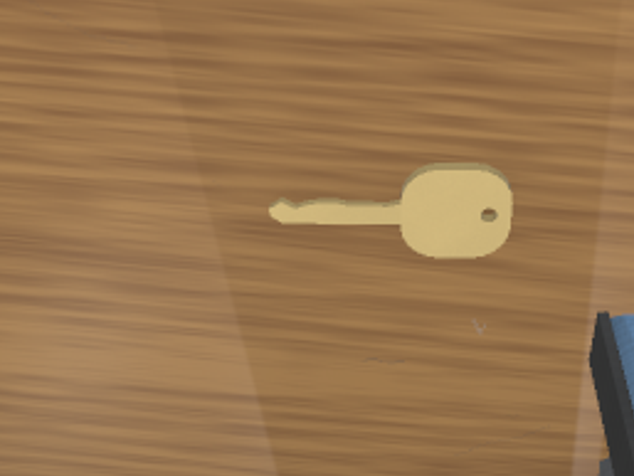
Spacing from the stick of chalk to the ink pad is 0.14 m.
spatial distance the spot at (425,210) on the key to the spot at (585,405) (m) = 0.082
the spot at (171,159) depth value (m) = 0.24
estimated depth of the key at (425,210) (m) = 0.24
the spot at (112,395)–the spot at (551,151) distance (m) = 0.14
